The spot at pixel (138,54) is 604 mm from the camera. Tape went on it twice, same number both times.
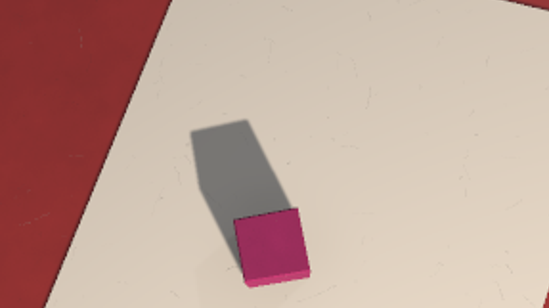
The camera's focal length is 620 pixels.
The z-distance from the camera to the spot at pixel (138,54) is 604 mm.
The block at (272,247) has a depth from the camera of 491 mm.
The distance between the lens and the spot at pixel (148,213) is 556 mm.
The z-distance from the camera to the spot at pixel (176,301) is 532 mm.
